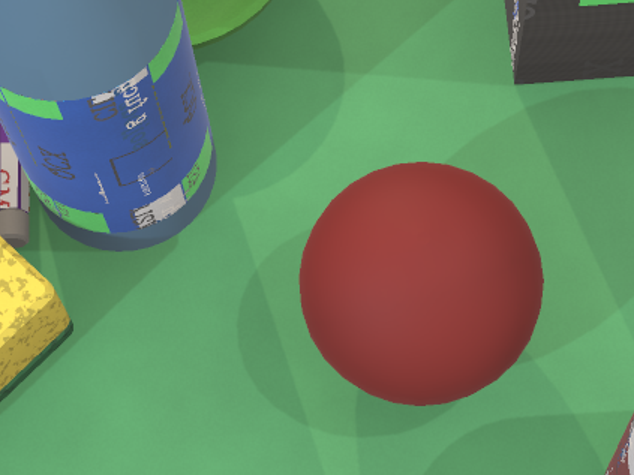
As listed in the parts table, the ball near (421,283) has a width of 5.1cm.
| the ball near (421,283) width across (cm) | 5.1 |
